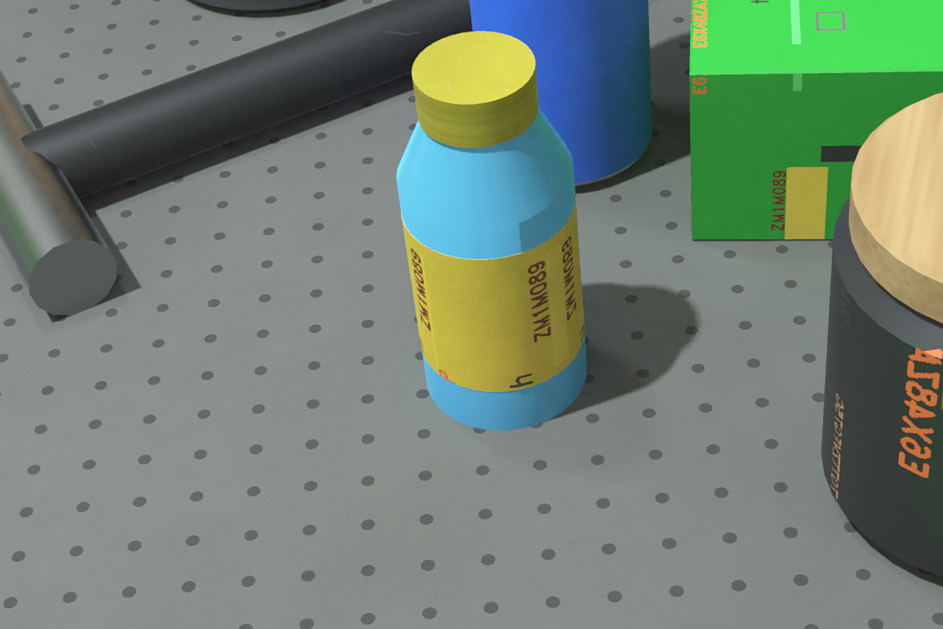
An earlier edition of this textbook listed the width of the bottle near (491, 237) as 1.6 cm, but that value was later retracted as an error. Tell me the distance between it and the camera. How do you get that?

Actual size: about 4.4 cm
Edges: (405, 241), (576, 220)
Size in the image = sqrt((576 - 405)^2 + (241 - 220)^2) = 172 px
Focal length: about 1870 px
Depth = focal length * actual size / size in the image = 1870 * 4.4 / 172 = 47.8 cm
